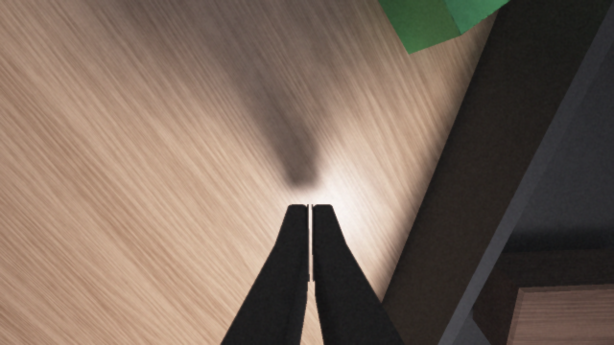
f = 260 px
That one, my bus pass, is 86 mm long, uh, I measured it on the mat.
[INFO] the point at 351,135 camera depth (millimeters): 124
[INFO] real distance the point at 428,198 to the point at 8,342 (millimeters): 265
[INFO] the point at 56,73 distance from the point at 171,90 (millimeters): 51
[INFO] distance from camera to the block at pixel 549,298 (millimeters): 114
